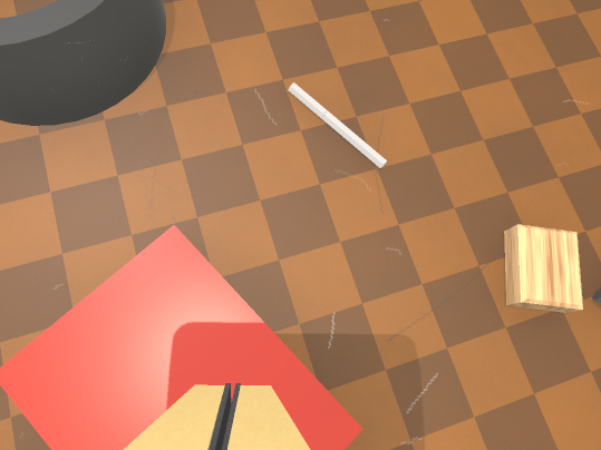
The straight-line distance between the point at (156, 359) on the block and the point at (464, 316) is 11 centimeters.
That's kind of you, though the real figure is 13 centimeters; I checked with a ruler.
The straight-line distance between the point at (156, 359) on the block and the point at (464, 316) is 13 centimeters.
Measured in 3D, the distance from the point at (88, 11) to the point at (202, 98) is 6 centimeters.
